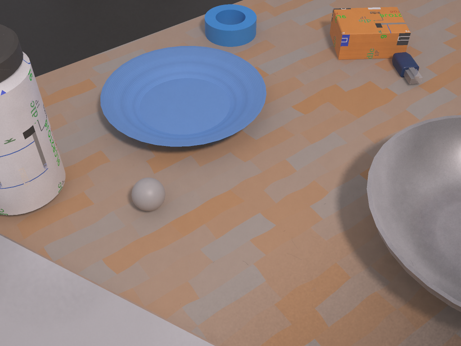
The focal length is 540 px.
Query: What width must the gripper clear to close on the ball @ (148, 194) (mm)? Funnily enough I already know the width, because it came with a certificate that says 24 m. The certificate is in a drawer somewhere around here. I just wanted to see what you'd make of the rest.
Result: 24 m can't be right. It looks like about 24 mm.
